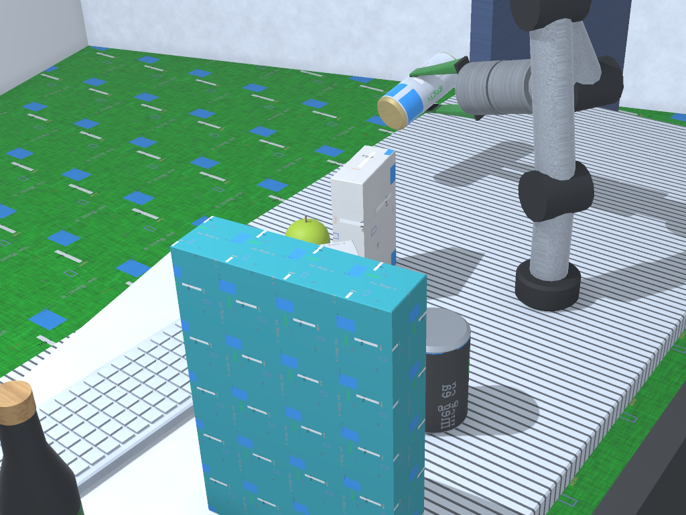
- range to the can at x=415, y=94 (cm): 135.5
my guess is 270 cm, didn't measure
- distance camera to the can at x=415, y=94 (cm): 135.5
